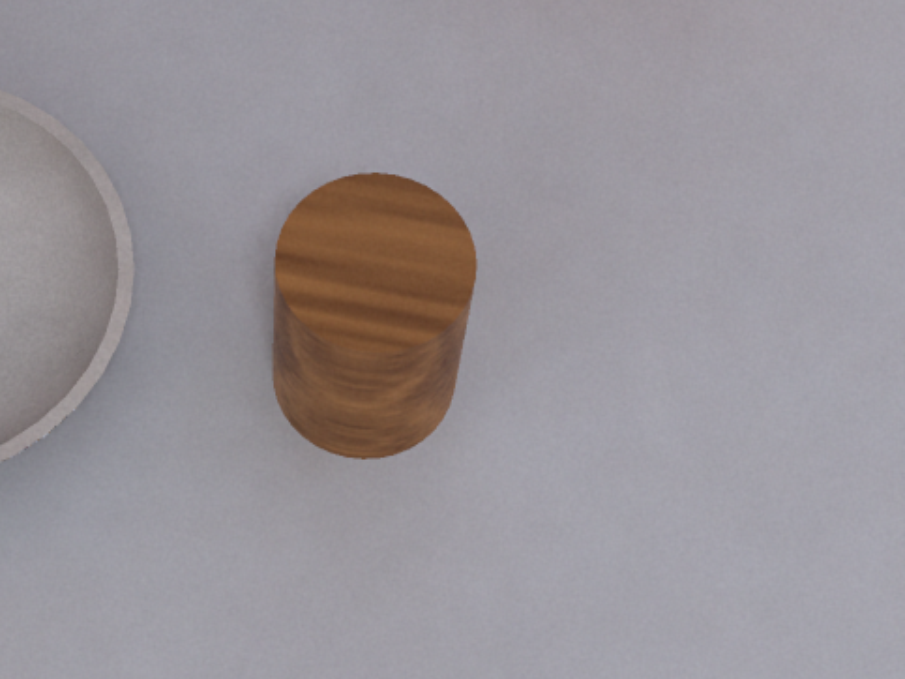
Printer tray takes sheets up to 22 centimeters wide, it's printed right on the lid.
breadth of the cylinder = 3 centimeters
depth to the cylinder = 42 centimeters
